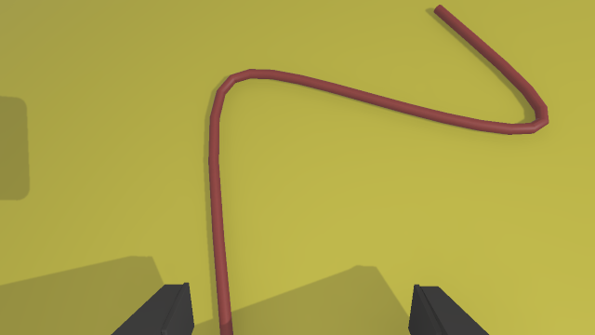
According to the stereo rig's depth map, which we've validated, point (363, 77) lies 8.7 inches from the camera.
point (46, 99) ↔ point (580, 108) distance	13.4 inches
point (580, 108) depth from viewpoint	7.6 inches
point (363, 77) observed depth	8.7 inches
